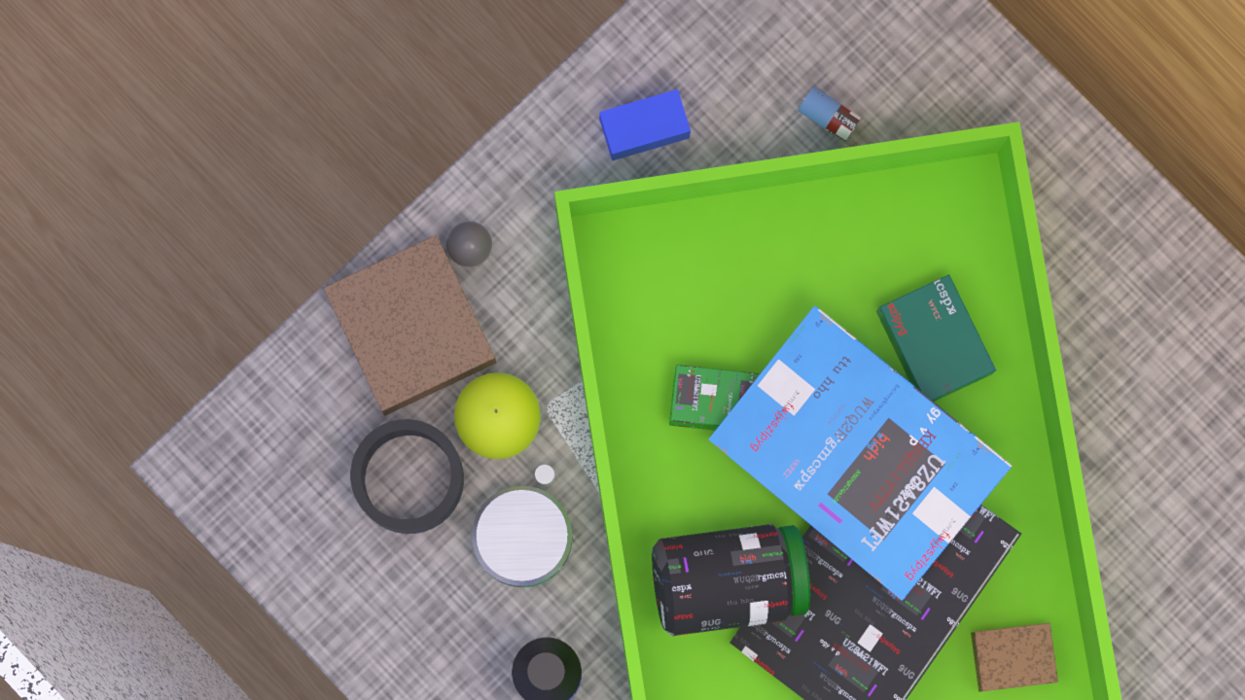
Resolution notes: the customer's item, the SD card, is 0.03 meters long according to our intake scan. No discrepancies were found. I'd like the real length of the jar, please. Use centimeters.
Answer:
Along its longest axis, the jar measures 13 centimetres.
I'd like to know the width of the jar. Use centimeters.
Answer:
For the jar, the width is 8 centimetres.
